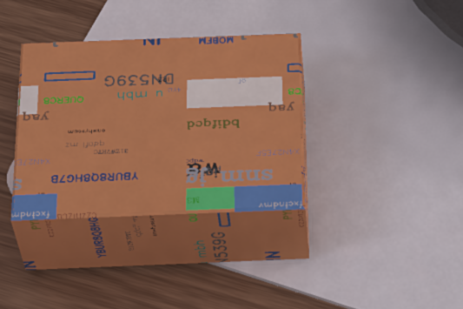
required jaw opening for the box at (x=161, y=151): 3.4 inches
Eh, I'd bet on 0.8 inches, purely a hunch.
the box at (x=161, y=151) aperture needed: 3.4 inches
